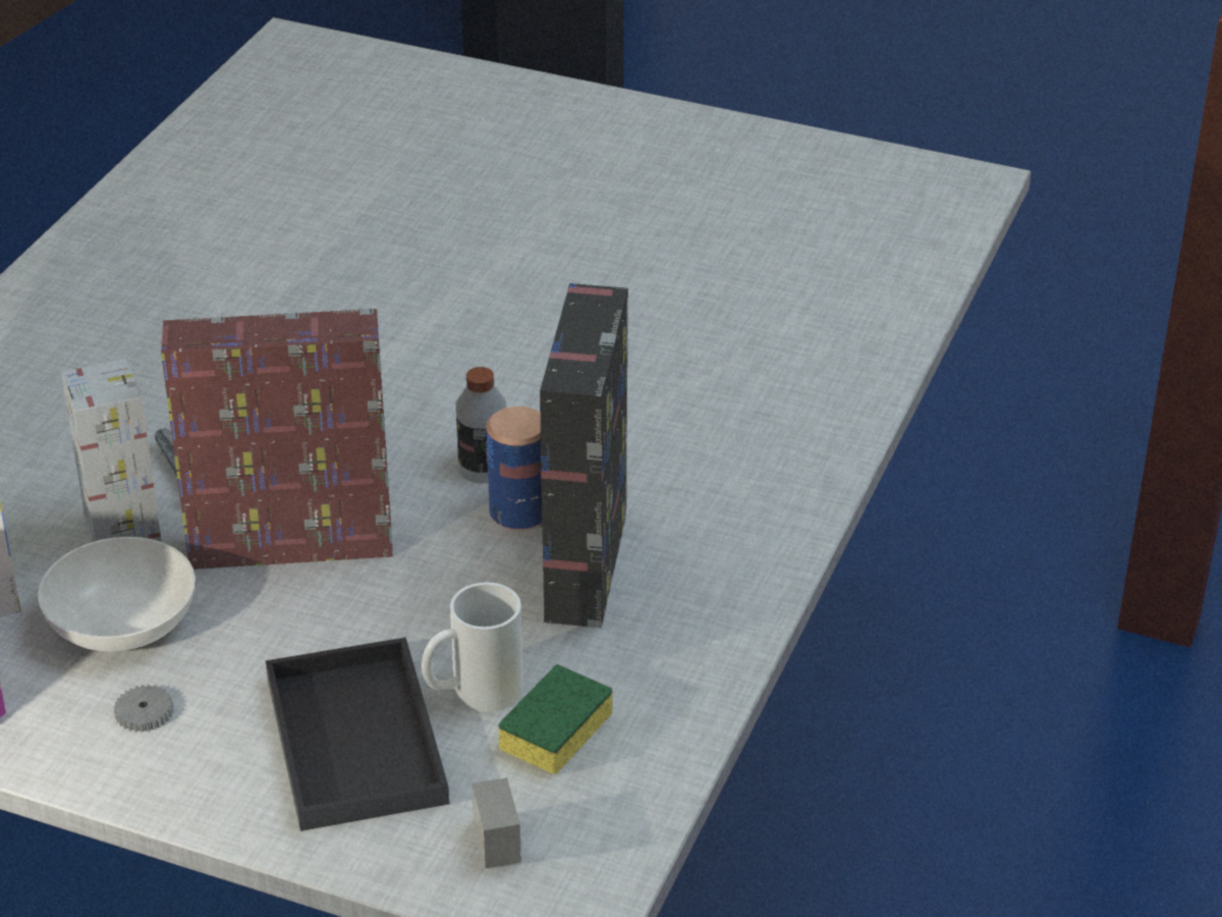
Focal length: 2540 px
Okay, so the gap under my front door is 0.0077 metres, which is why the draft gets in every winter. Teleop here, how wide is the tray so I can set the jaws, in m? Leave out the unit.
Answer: 0.15
